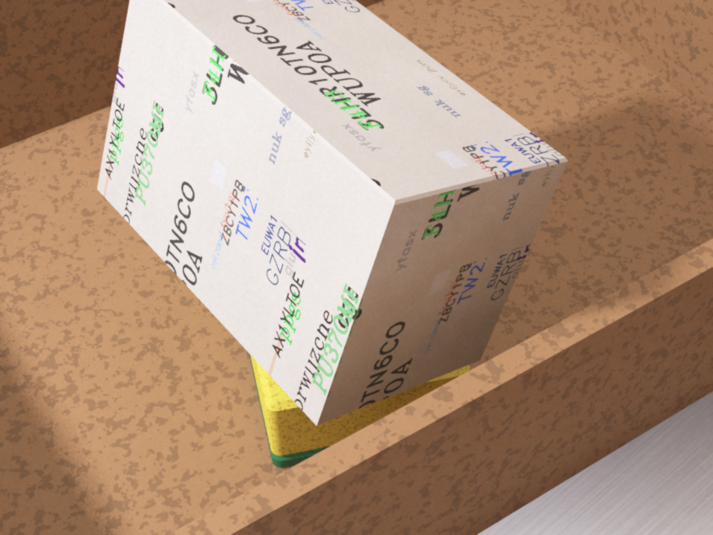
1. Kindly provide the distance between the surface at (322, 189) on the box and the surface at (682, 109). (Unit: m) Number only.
0.253
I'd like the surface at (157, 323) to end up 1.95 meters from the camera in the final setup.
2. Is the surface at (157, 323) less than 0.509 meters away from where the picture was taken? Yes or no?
yes
